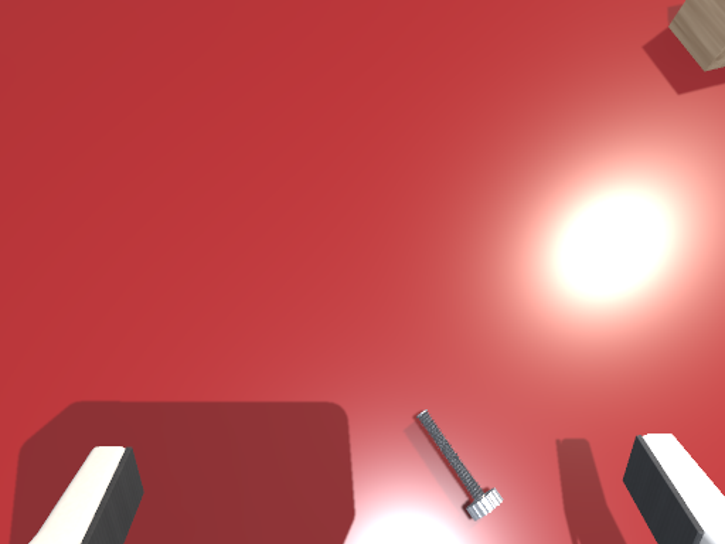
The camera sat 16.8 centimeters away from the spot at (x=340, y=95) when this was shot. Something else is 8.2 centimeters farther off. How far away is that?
That comes to 25 centimeters.
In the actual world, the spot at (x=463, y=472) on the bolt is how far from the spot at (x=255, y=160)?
Straight-line distance, the spot at (x=463, y=472) on the bolt to the spot at (x=255, y=160): 9.9 centimeters.
